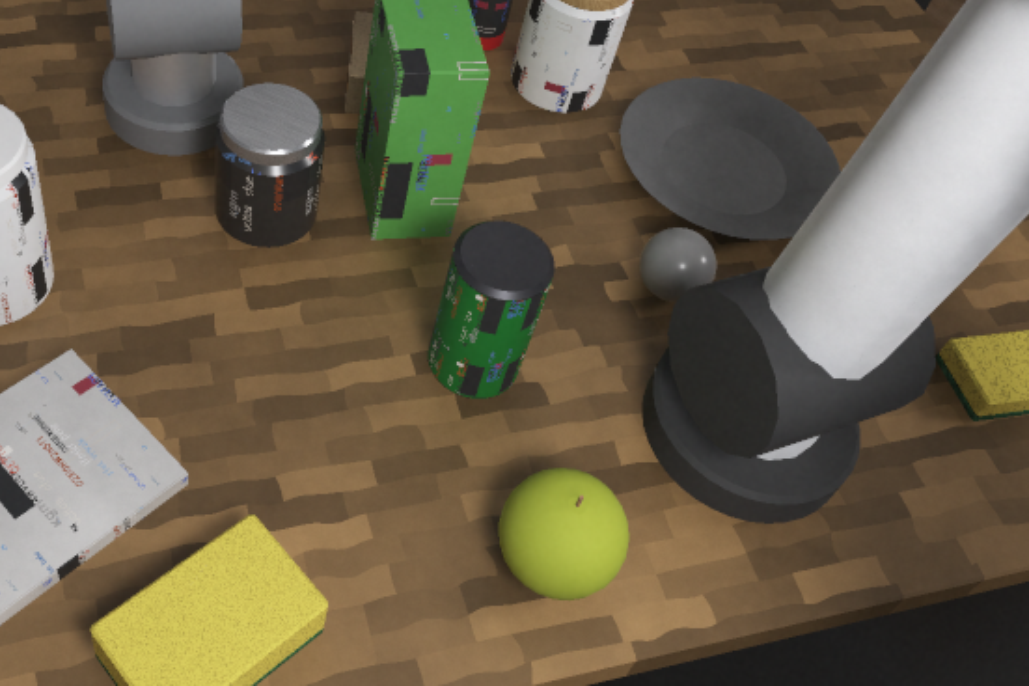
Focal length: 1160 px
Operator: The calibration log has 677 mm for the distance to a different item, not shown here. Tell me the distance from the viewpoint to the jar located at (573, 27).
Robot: Roughly 940 mm from the viewpoint.
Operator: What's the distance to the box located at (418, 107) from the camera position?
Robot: It's roughly 796 mm from the lens.
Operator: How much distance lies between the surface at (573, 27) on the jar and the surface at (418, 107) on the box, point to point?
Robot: That's roughly 210 mm.
